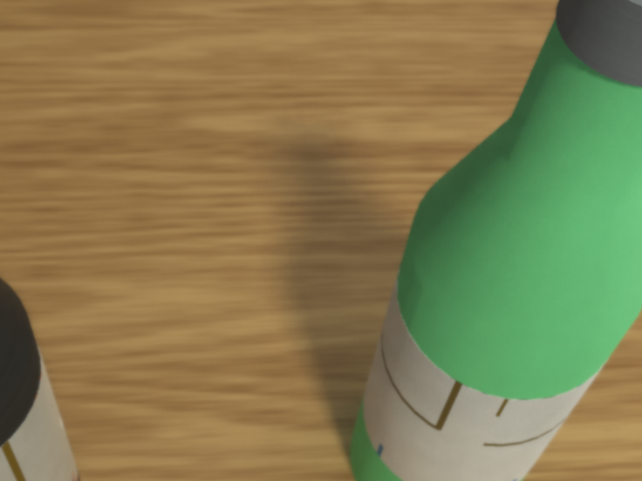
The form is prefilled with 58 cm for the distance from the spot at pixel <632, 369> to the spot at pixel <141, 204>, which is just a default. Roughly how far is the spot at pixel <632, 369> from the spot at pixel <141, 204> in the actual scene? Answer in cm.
About 20.7 cm

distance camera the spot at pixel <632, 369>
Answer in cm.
About 39.3 cm

